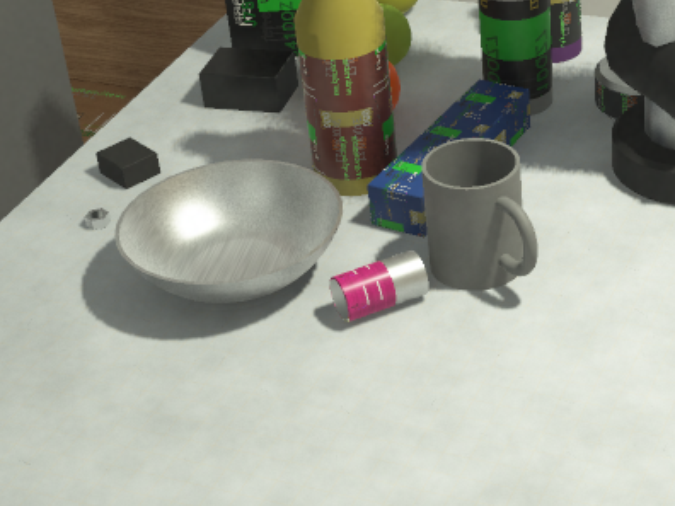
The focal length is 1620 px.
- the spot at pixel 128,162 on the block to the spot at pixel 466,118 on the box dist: 26.9 centimeters.
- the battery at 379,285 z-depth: 111 centimeters.
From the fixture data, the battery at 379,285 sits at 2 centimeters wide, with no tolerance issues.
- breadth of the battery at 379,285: 2 centimeters.
